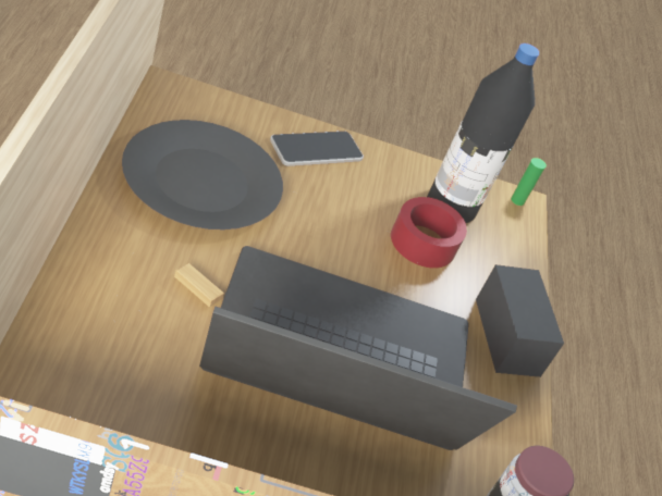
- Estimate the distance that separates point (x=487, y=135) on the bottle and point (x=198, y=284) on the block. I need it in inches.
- 19.3 inches.
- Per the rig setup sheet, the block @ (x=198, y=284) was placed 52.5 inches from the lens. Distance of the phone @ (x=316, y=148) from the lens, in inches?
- 64.1 inches.
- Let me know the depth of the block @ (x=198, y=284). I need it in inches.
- 52.5 inches.
